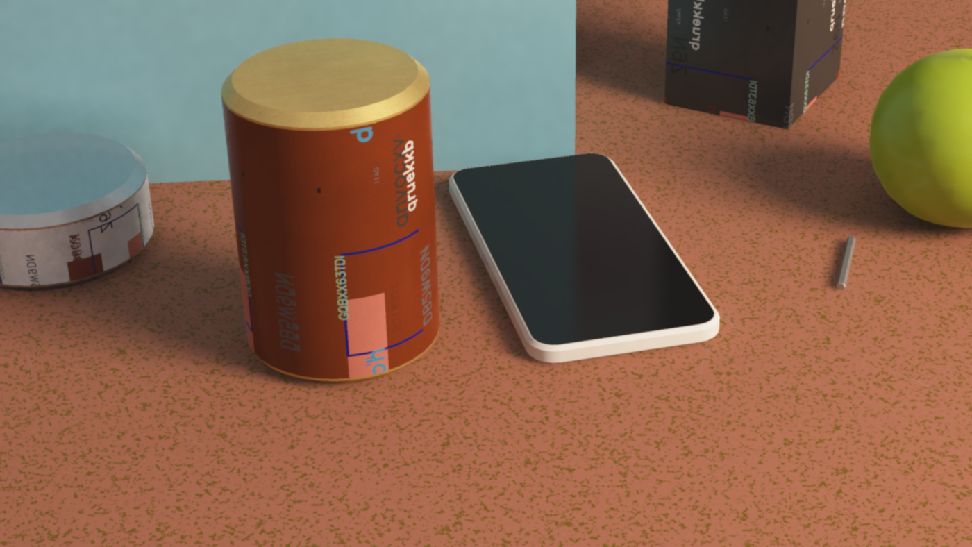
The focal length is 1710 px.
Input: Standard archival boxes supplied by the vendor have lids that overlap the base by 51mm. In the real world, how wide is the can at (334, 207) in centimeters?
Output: Approximately 7.2 centimeters.
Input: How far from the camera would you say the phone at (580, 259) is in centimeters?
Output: Approximately 69.4 centimeters.
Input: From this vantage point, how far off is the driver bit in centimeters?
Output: Approximately 69.7 centimeters.
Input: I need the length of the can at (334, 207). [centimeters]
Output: Approximately 12.6 centimeters.
